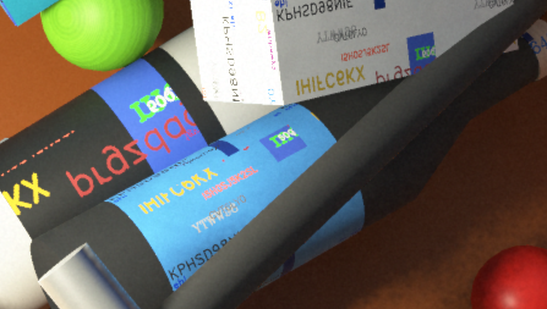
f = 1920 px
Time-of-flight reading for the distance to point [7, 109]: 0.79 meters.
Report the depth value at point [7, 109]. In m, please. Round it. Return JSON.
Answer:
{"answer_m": 0.79}
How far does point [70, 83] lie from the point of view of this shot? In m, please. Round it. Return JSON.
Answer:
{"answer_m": 0.79}
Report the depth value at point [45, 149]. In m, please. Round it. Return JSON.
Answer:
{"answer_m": 0.72}
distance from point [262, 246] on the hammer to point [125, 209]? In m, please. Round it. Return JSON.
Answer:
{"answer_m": 0.06}
